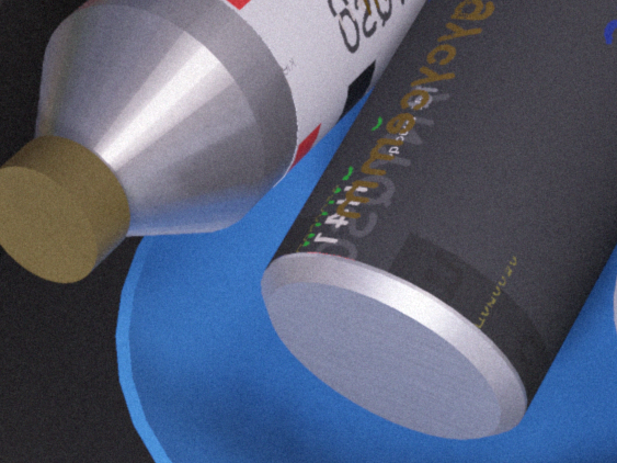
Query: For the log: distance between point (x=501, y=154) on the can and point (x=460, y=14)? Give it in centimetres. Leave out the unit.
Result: 4
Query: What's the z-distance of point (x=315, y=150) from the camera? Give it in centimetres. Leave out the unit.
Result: 75.1
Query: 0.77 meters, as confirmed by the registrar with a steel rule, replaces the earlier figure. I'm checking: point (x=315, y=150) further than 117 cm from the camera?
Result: No.
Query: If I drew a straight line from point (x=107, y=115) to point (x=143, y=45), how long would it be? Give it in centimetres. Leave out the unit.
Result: 1.8
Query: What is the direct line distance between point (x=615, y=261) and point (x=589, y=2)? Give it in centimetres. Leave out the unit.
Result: 9
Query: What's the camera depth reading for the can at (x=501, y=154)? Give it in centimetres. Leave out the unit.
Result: 67.3
